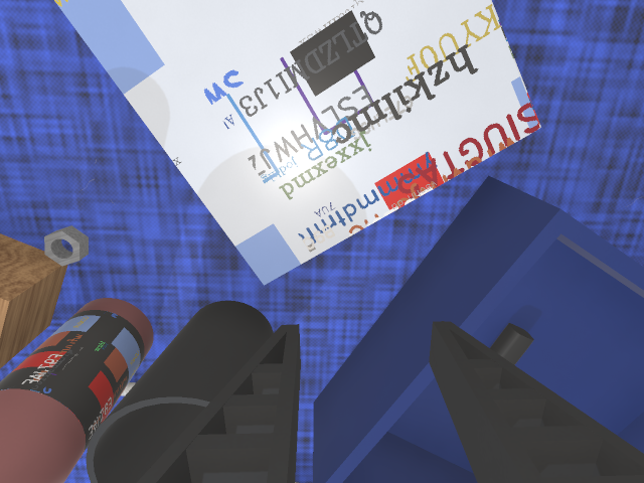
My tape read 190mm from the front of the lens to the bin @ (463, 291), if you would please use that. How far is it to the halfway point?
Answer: That comes to 95mm.
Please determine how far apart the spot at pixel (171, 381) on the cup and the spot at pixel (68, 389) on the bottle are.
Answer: It comes to 58mm.
